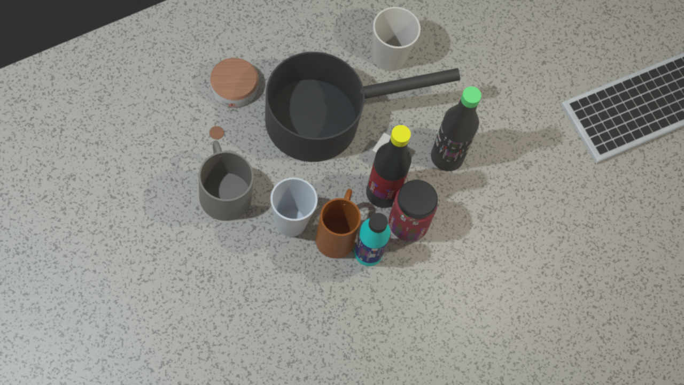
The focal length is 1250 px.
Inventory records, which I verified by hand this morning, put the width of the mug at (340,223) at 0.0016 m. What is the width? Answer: Roughly 0.07 m. The 0.0016 m figure must have the wrong number or unit.
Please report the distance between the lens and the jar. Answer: approximately 2.05 m
